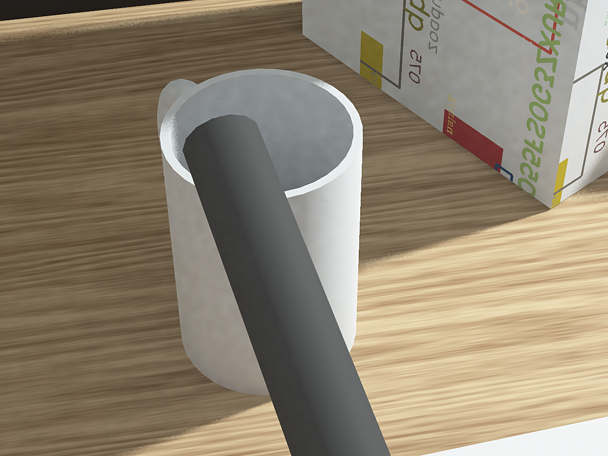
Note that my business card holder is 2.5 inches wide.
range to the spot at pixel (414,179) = 21.5 inches
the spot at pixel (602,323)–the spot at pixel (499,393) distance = 2.1 inches
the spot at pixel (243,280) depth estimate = 12.6 inches
